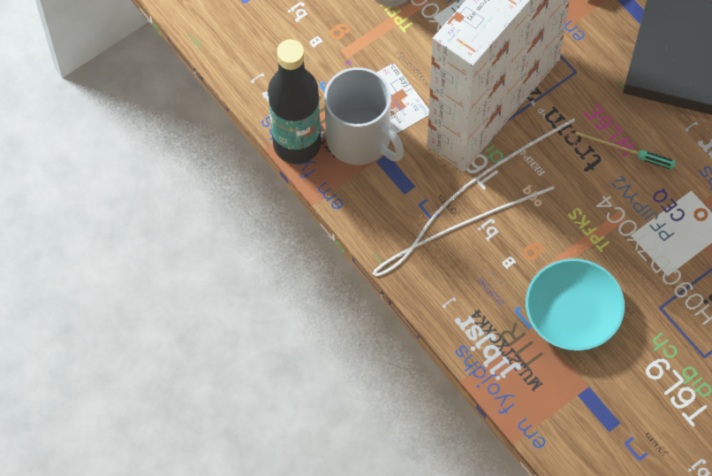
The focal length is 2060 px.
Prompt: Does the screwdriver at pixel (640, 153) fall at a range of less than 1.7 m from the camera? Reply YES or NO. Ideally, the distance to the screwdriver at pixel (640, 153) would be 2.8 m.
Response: NO

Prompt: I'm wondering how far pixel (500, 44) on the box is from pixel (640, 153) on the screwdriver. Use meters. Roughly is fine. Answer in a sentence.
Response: The direct distance between pixel (640, 153) on the screwdriver and pixel (500, 44) on the box works out to 0.3 m.

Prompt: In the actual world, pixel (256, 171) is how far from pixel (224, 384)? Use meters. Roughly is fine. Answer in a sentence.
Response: A straight line from pixel (256, 171) to pixel (224, 384) would be 0.4 m long.

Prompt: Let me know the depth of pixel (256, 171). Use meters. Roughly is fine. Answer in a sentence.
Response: The camera is separated from pixel (256, 171) by 3.3 m.

